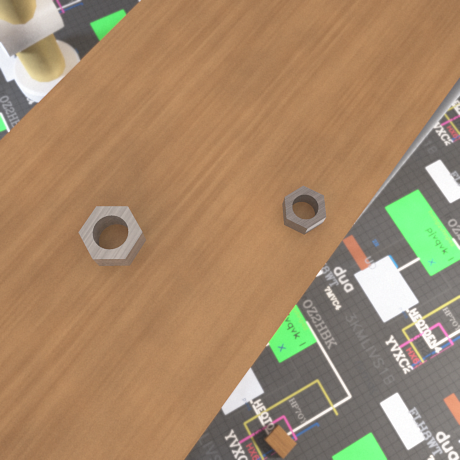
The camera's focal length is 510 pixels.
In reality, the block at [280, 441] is 40 mm wide.
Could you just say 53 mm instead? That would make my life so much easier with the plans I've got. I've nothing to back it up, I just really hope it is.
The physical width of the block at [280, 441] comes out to 40 mm.
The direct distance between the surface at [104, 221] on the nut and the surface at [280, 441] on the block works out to 655 mm.
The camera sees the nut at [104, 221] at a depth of 246 mm.
